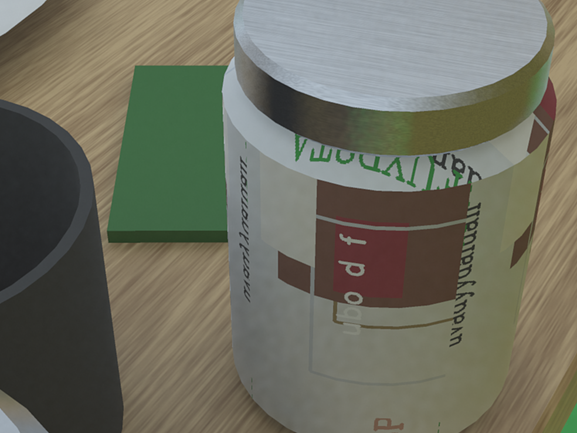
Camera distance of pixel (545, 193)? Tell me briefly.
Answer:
0.385 m, roughly.
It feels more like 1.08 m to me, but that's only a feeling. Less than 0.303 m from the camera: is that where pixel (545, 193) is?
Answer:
No.
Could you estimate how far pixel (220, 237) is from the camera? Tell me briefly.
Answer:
Depth: 0.364 m.
